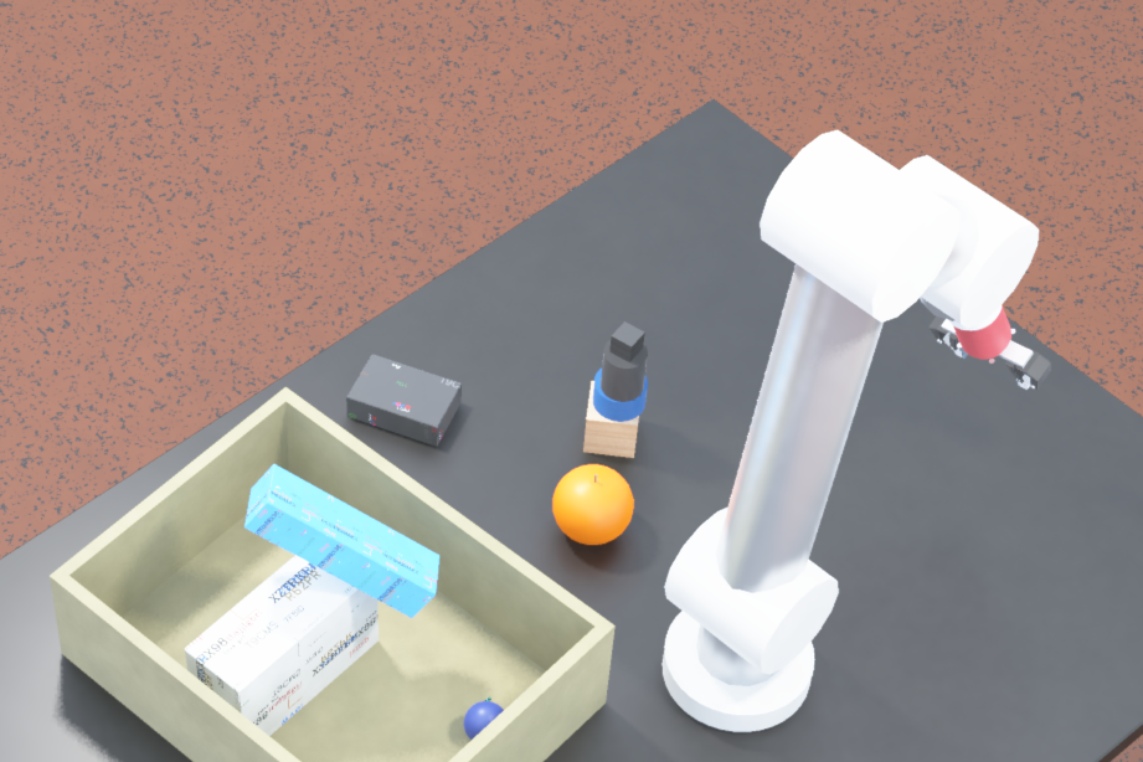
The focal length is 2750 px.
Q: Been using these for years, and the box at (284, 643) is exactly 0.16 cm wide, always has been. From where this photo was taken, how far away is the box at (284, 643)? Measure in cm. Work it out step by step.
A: 0.16 cm can't be right, so I'll go by the picture.
Physical size ~ 15.6 cm
Endpoints: (222, 696), (350, 584)
Size in pixels = sqrt((350 - 222)**2 + (696 - 584)**2) = 170 px
Distance from the camera = focal length * physical size / size in pixels = 2750 * 15.6 / 170 = 252.4 cm
